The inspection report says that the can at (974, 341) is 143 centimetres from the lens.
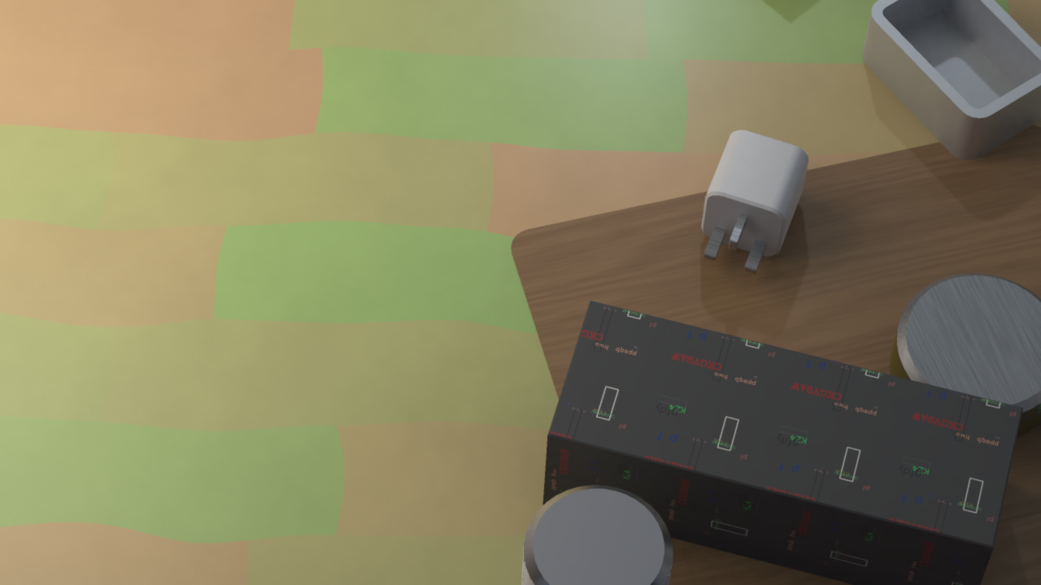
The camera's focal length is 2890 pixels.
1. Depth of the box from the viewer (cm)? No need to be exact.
135
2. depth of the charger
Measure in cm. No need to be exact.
146
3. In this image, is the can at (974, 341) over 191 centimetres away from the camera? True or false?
False
